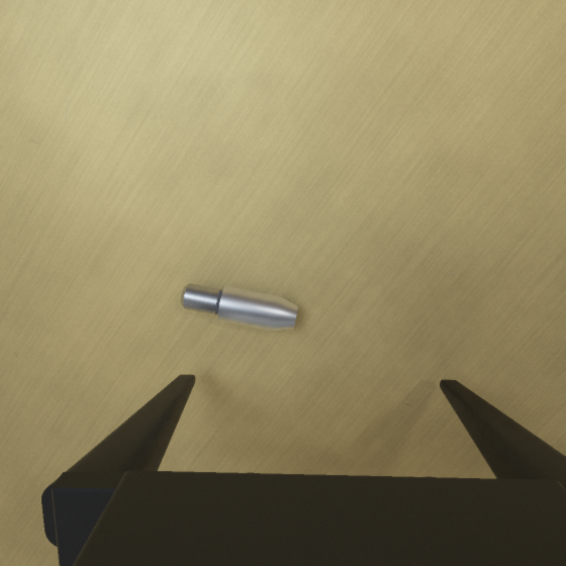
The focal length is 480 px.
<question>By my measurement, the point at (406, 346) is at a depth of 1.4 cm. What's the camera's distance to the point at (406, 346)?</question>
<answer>Roughly 17.5 cm. The 1.4 cm figure must have the wrong number or unit.</answer>
